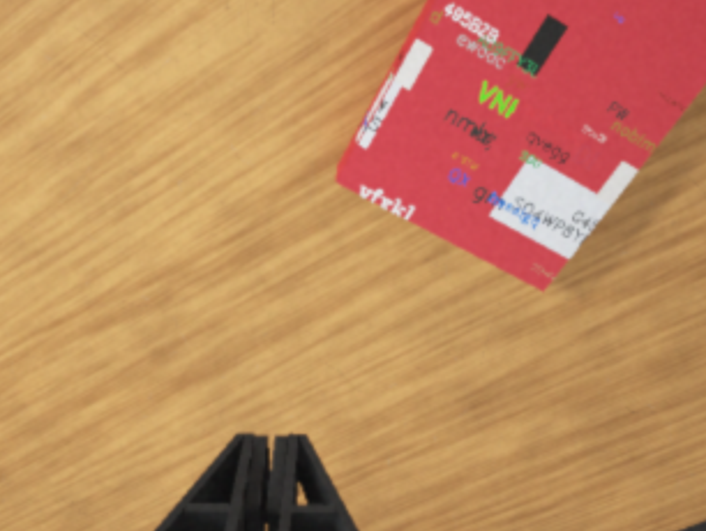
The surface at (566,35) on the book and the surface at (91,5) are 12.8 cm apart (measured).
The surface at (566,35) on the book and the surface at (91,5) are 12.8 cm apart.
